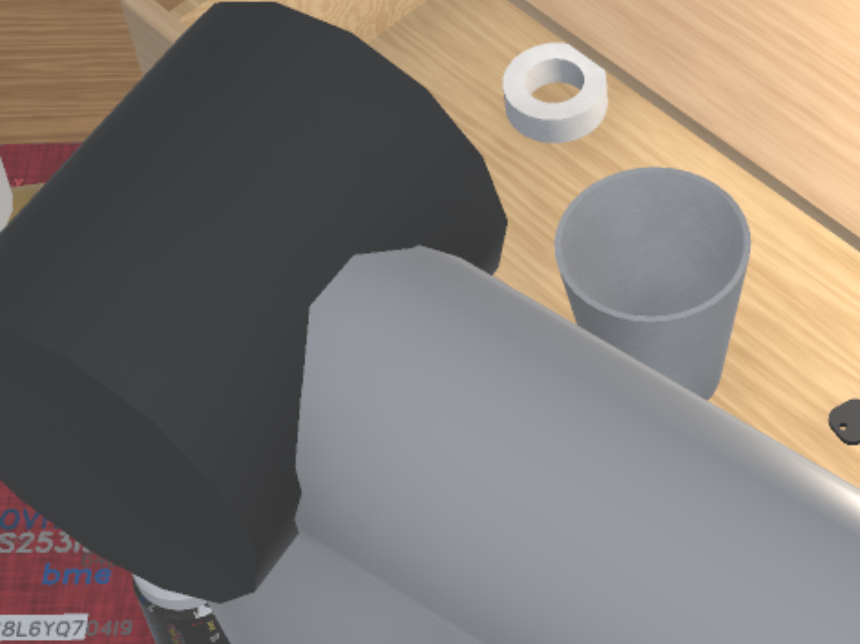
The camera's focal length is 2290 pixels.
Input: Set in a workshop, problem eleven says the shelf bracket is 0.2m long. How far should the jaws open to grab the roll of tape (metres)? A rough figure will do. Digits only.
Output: 0.05
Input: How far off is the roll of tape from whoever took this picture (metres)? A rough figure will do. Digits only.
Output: 1.21
